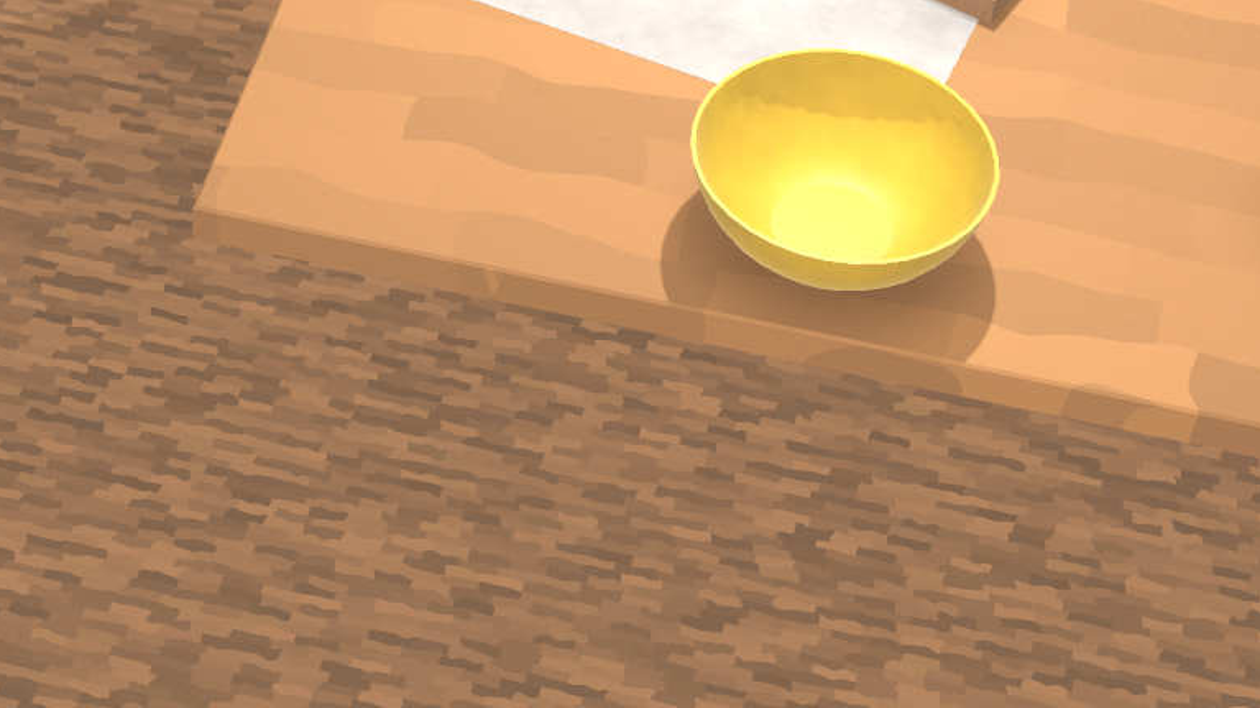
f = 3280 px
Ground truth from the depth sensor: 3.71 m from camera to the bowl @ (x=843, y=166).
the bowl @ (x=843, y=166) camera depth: 3.71 m
